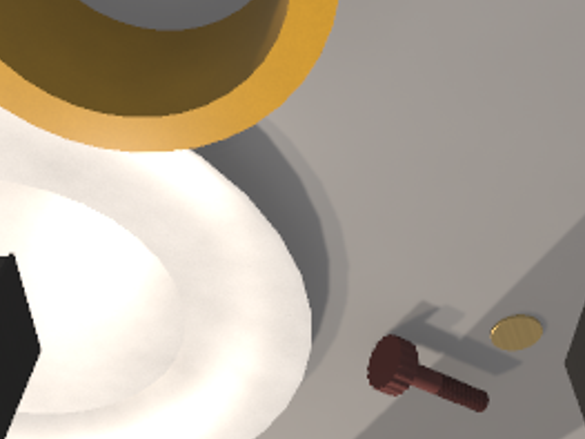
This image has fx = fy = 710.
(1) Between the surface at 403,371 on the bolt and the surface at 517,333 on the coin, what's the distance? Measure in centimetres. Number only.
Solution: 5.4
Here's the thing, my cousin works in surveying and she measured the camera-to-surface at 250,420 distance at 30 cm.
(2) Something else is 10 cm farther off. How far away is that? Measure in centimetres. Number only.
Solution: 40
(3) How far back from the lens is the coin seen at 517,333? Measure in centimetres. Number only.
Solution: 28
